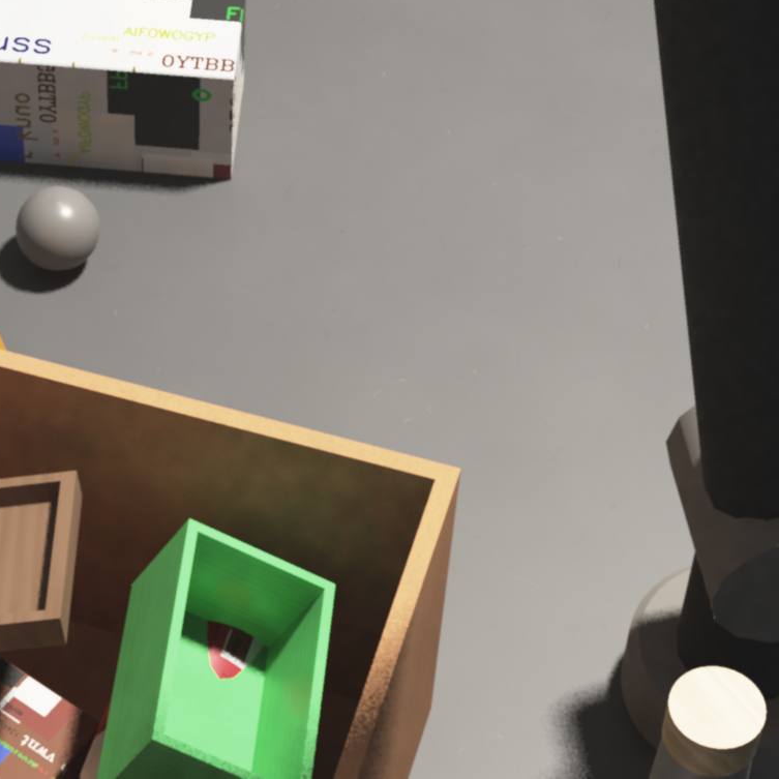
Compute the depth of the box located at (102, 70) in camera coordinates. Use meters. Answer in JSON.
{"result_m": 1.47}
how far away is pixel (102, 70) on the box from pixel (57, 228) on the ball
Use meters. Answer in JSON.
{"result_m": 0.08}
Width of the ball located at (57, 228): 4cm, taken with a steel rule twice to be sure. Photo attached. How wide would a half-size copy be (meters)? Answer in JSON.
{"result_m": 0.02}
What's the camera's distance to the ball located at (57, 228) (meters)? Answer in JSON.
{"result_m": 1.48}
